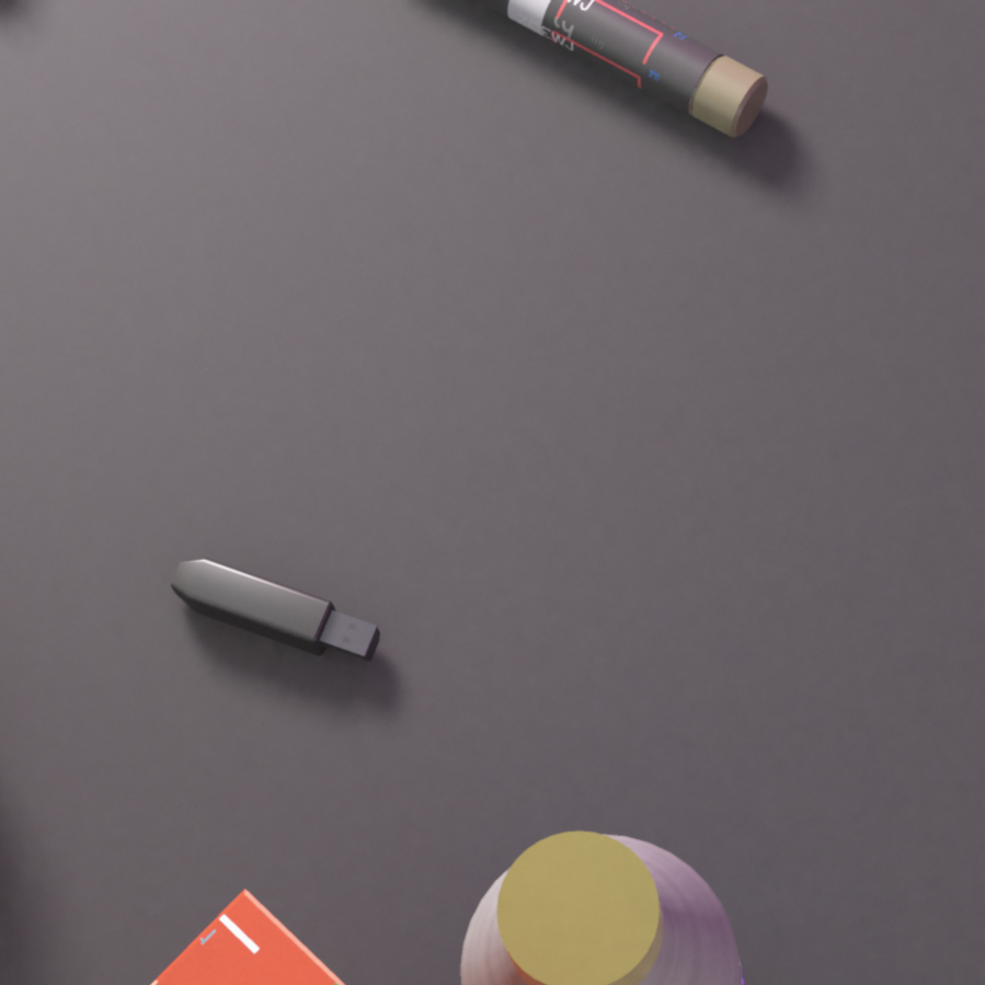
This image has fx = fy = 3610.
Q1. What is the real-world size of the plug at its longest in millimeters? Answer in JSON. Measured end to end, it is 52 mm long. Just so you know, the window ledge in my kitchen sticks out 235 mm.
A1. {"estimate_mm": 52}

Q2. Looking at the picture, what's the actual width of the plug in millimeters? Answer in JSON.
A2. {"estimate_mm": 13}

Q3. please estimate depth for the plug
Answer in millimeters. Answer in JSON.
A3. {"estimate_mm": 854}

